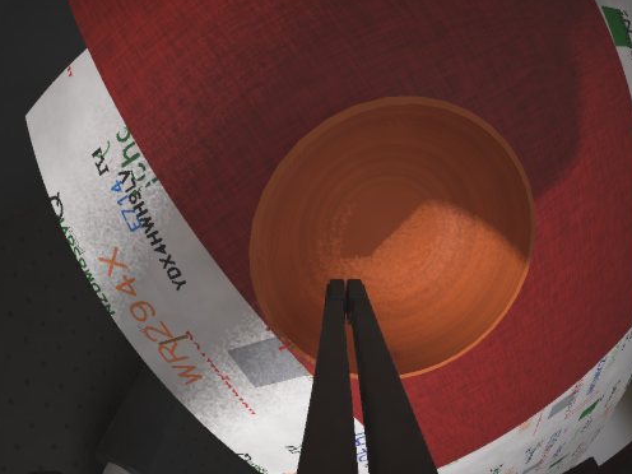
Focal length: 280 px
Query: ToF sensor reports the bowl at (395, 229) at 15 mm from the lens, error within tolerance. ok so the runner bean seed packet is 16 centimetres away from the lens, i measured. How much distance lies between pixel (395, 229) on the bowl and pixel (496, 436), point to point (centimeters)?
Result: 33 centimetres
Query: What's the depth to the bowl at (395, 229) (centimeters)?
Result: I think there's been a mix-up: it looks like 15 centimetres, not 15 mm.
